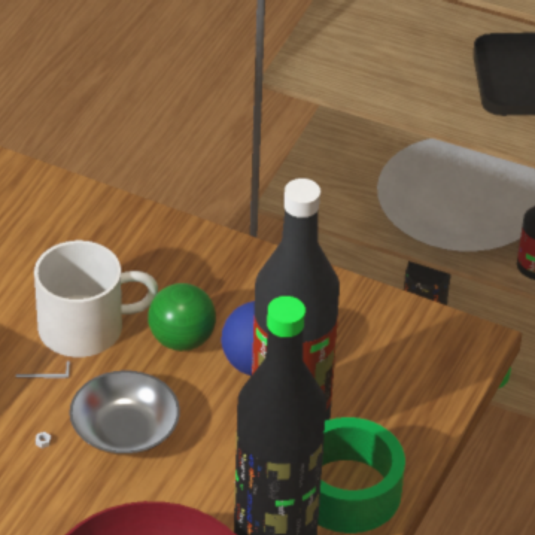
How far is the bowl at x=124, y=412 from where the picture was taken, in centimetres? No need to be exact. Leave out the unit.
220
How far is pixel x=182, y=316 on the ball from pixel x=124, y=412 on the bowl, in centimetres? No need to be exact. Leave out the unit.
11
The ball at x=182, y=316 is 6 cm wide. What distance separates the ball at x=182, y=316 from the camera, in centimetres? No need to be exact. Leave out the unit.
209
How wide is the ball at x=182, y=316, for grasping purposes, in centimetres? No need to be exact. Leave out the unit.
6
